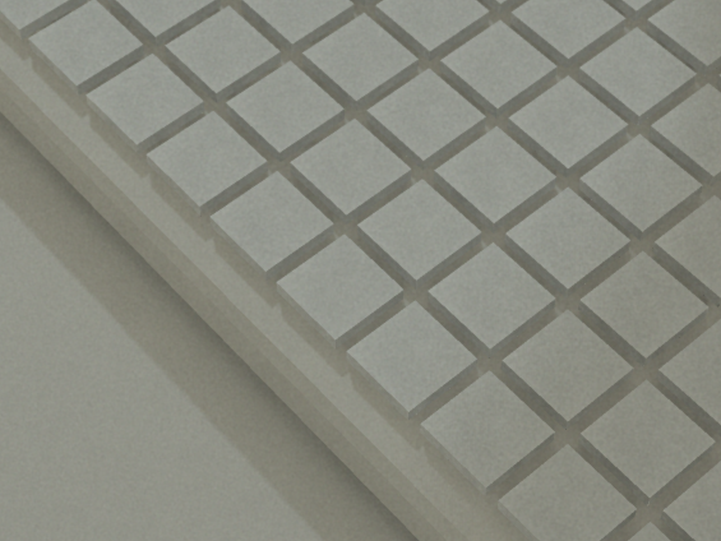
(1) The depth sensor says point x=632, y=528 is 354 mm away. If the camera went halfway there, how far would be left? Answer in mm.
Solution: Going by the figure you gave, it's 177 mm.
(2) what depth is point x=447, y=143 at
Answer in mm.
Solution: It's 404 mm away.
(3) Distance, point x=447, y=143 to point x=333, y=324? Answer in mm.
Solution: I get 55 mm.
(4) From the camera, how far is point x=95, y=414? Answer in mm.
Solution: It's 388 mm away.
